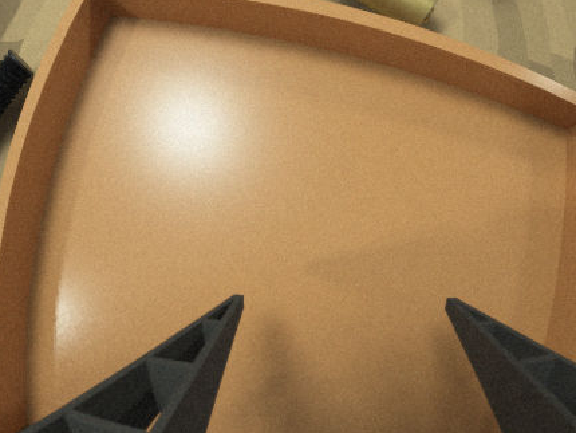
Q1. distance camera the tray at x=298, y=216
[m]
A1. 0.142 m

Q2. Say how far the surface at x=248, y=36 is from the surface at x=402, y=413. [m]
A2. 0.181 m

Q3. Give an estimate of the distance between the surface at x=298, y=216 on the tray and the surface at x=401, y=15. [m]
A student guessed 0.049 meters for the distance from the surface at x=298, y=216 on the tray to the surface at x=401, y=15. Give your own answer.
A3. 0.1 m

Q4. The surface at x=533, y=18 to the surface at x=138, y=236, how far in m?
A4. 0.246 m

